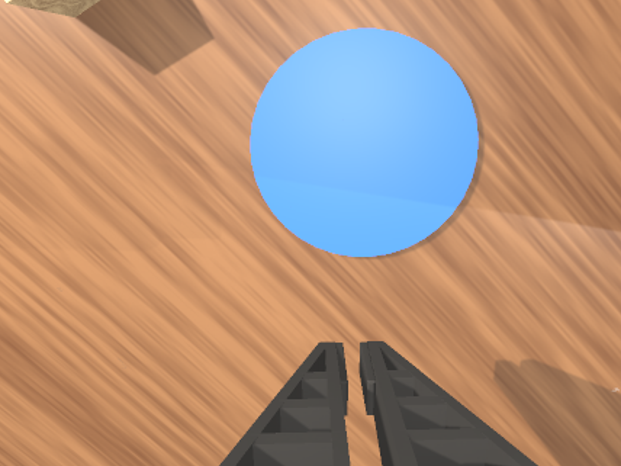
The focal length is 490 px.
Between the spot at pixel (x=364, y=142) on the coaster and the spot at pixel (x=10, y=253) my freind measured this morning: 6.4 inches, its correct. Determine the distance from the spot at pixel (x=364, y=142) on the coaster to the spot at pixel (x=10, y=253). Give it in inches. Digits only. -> 6.4
